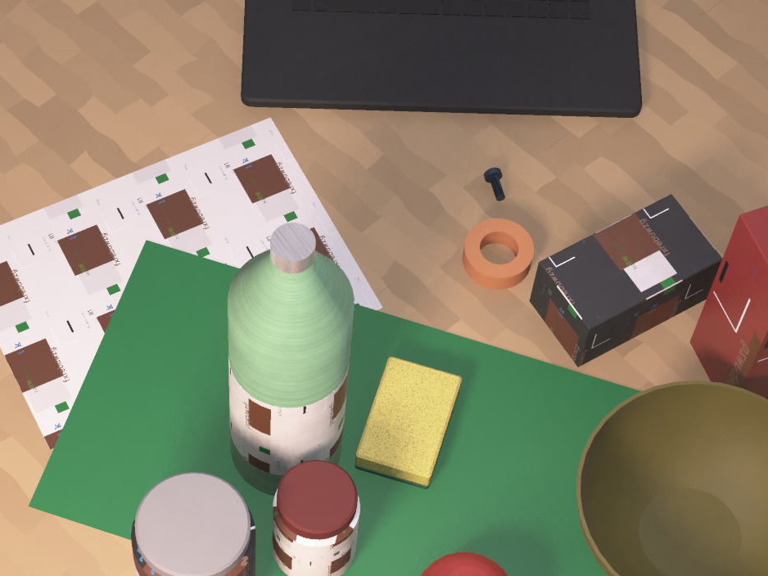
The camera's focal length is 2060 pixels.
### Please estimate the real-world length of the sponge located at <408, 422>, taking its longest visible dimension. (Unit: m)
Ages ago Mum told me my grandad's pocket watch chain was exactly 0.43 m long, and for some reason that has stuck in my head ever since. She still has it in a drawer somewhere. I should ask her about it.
0.1 meters

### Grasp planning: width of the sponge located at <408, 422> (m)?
0.06 meters

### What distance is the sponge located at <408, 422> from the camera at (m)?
1.62 meters

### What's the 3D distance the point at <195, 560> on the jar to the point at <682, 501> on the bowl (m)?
0.41 meters

